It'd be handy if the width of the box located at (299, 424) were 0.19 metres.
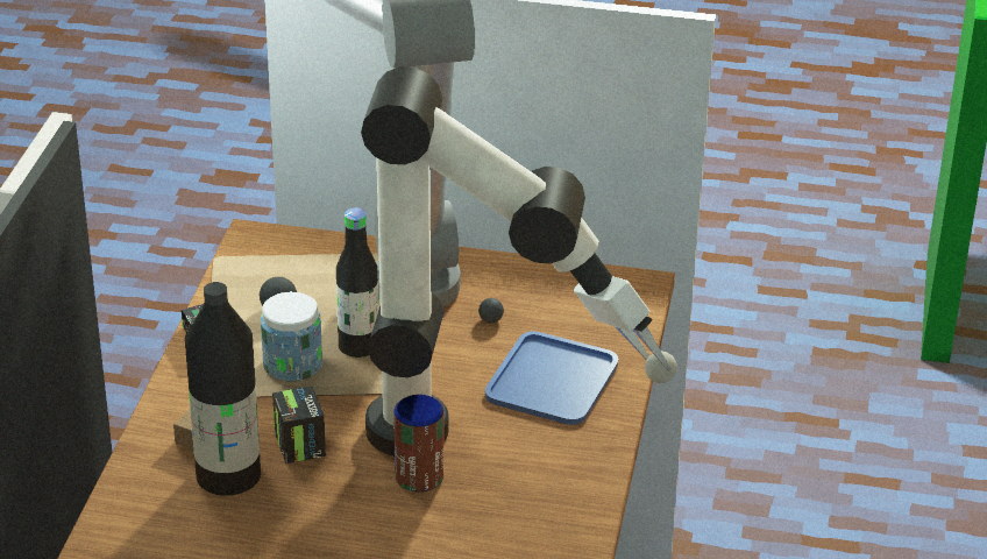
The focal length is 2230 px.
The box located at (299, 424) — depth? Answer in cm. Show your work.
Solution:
Real size ≈ 7.0 cm
Endpoints: (275, 428), (324, 420)
Size in pixels = √((324 - 275)² + (428 - 420)²) = 50 px
Depth = focal length · real size / size in pixels = 2230 · 7.0 / 50 = 312.2 cm
